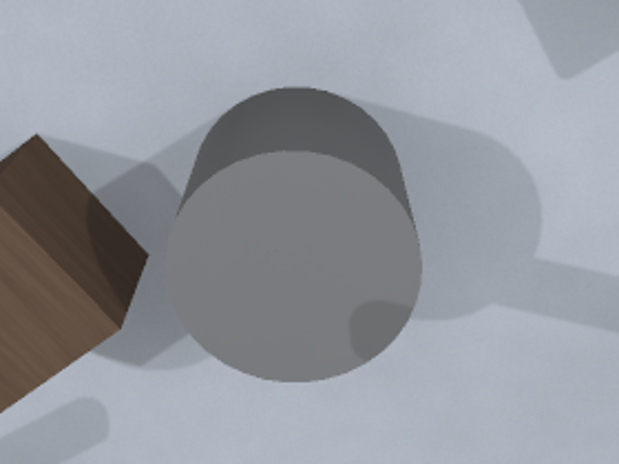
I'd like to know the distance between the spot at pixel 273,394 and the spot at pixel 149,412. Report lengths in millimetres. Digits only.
34
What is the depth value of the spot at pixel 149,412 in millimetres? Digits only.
261
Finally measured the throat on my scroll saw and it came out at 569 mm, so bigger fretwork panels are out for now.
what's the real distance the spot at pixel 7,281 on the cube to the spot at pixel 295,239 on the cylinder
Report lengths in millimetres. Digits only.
61
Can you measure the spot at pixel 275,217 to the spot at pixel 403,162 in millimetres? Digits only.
56
